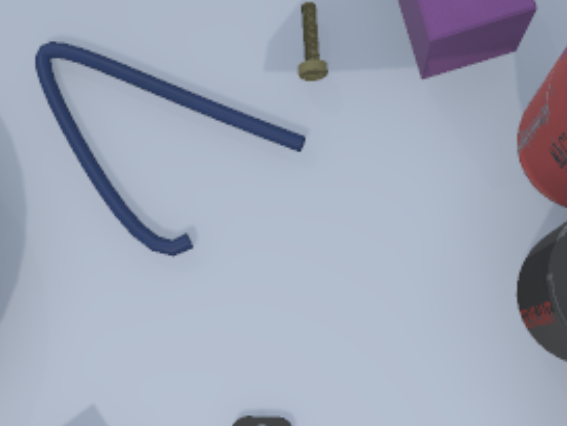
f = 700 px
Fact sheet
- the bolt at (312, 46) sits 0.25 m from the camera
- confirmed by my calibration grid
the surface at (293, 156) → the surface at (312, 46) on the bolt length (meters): 0.04
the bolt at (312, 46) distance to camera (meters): 0.25
